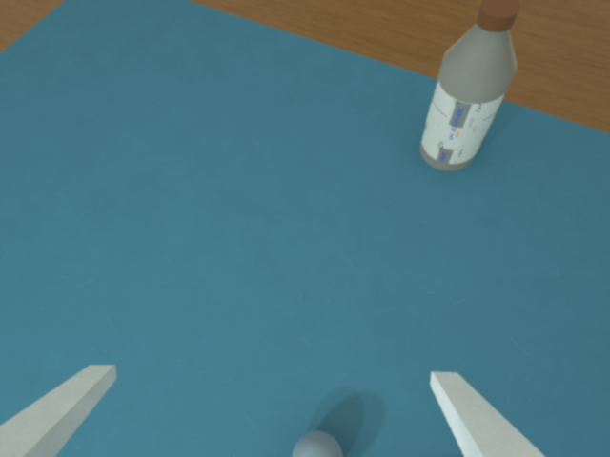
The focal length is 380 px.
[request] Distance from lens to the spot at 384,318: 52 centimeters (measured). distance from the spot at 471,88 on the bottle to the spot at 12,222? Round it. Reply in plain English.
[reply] I get 74 centimeters.
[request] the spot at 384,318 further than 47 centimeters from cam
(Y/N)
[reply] Y
